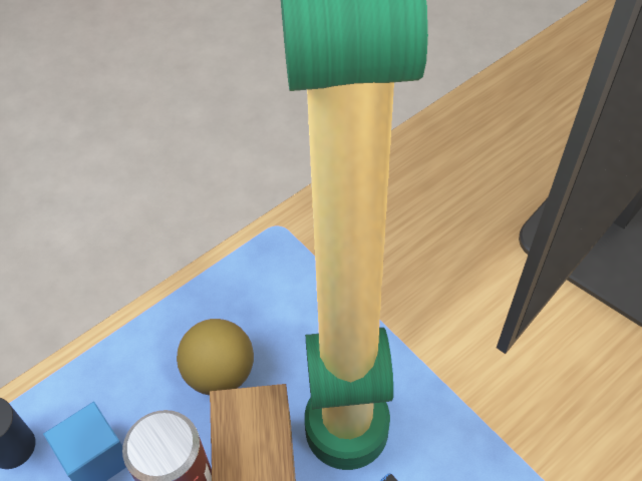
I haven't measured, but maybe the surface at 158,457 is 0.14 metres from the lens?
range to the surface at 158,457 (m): 0.556
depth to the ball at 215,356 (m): 0.677
